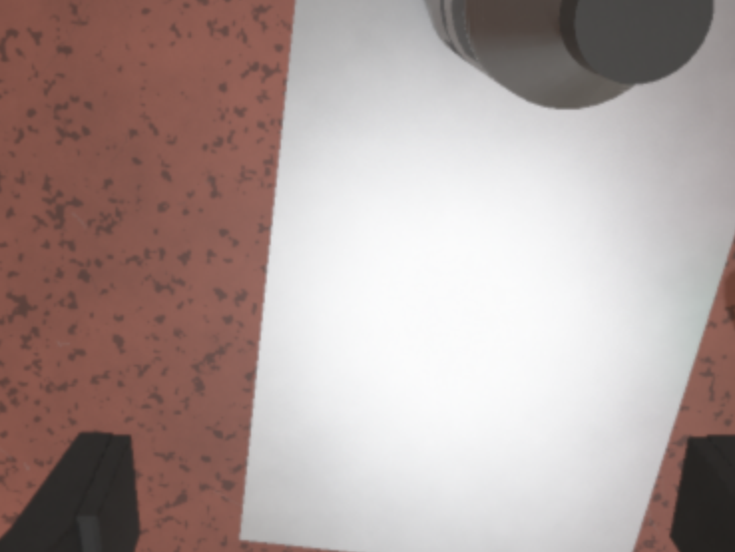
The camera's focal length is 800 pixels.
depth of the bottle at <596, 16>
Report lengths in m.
0.181
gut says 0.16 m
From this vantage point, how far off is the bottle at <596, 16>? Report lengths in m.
0.181
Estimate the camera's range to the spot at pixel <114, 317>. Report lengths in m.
0.378
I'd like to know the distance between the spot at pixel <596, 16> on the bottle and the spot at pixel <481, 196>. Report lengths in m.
0.185
